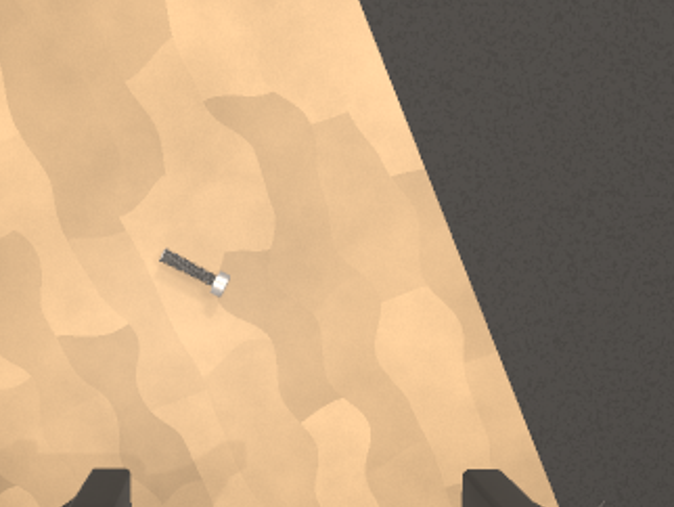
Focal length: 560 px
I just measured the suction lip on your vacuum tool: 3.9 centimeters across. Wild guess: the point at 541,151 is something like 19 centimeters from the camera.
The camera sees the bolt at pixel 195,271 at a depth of 20 centimeters.
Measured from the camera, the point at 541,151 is 23 centimeters away.
